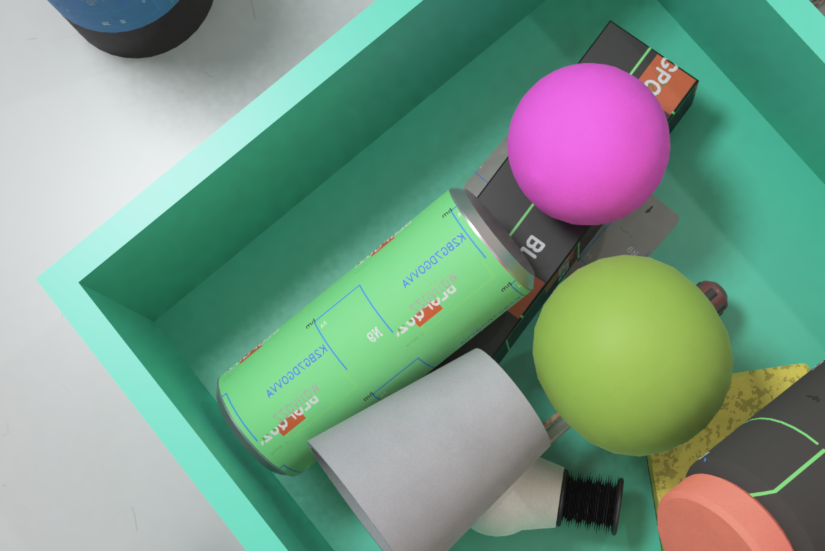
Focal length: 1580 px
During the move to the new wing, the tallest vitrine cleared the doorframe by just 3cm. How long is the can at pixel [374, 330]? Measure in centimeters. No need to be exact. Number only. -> 14
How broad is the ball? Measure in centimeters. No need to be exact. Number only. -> 7
